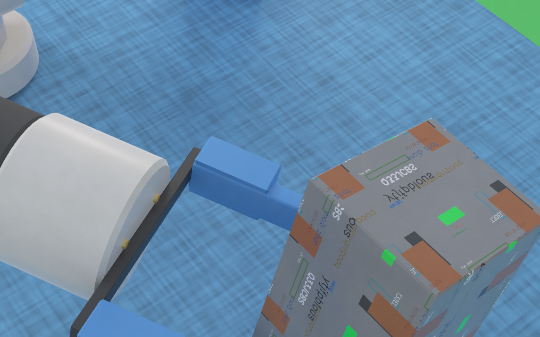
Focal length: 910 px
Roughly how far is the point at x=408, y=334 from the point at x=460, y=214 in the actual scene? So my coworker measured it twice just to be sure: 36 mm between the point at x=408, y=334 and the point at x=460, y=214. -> 36 mm
